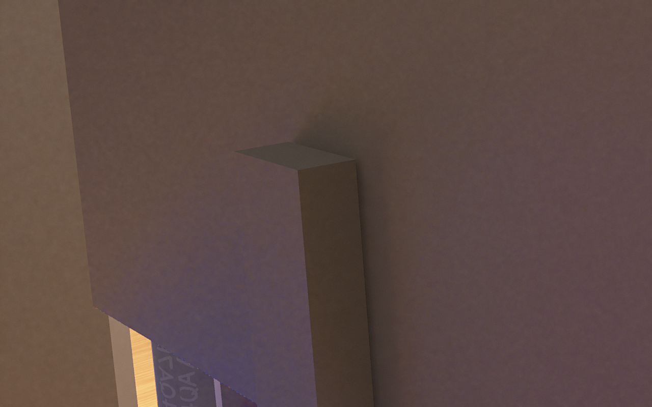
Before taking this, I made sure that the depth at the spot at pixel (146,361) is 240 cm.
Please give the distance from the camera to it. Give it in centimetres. 240 cm.
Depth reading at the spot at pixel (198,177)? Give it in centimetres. ~54.2 cm.
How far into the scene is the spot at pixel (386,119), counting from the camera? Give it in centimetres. ~42.2 cm.
